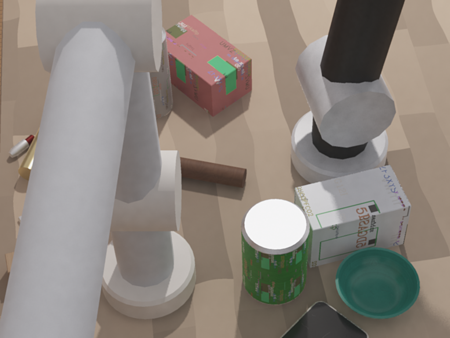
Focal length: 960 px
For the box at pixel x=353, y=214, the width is 11.8 centimetres.
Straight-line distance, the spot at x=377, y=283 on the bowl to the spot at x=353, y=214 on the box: 9 centimetres.
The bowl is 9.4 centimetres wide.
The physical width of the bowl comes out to 9.4 centimetres.
